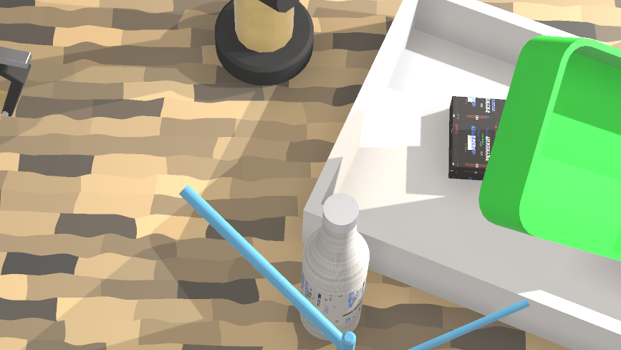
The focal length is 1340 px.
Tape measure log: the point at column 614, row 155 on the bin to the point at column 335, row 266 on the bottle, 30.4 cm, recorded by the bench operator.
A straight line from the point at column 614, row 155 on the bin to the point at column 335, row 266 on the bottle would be 30.4 cm long.
